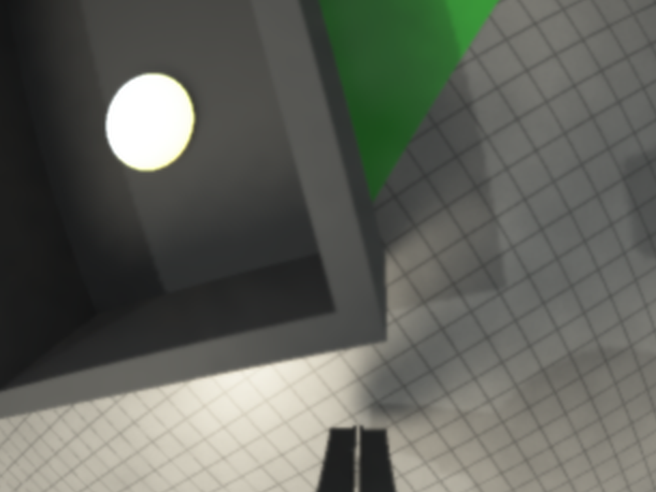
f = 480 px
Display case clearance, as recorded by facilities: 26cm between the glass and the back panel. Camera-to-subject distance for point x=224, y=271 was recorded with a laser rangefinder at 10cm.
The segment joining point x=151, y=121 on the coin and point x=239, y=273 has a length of 4cm.
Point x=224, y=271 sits 10cm from the camera.
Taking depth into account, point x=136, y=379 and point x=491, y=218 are 7cm apart.
